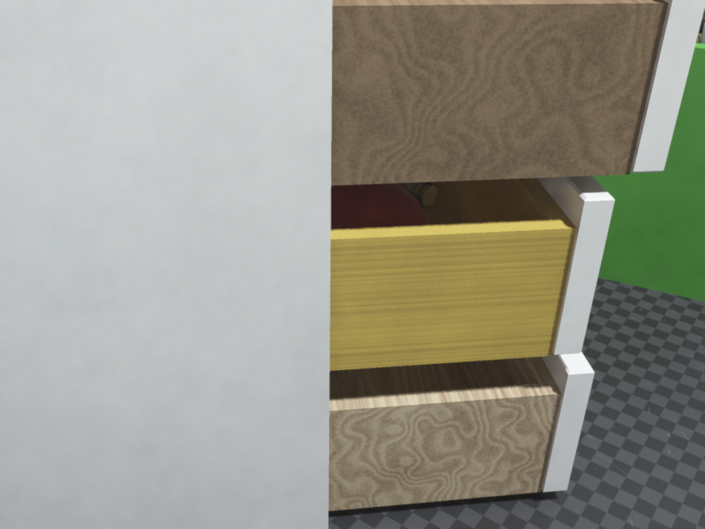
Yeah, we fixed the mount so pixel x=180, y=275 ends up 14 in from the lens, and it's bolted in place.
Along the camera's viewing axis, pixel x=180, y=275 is 14 in out.
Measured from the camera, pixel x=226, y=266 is 14 in away.
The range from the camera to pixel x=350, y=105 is 13.4 in.
